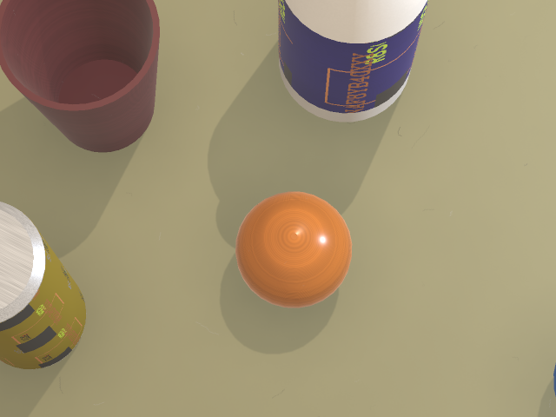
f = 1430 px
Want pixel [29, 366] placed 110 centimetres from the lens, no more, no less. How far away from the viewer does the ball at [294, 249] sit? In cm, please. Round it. The z-distance from the camera to the ball at [294, 249] is 66 centimetres.
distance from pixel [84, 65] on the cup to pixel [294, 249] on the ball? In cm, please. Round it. The segment joining pixel [84, 65] on the cup and pixel [294, 249] on the ball has a length of 16 centimetres.
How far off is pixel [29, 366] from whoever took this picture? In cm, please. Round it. The distance from the camera to pixel [29, 366] is 69 centimetres.
